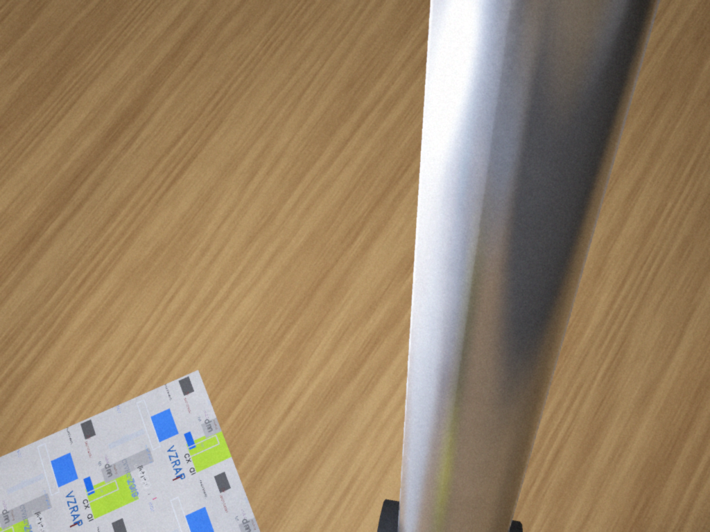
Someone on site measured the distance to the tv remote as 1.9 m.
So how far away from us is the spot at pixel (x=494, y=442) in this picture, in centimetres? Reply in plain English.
Approximately 29cm.
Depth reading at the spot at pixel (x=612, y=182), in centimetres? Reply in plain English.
Estimated at 67.2cm.
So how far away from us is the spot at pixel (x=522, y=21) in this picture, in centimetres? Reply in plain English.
17.1cm from the camera.
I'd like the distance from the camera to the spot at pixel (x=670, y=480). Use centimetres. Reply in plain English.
Close to 58.1cm.
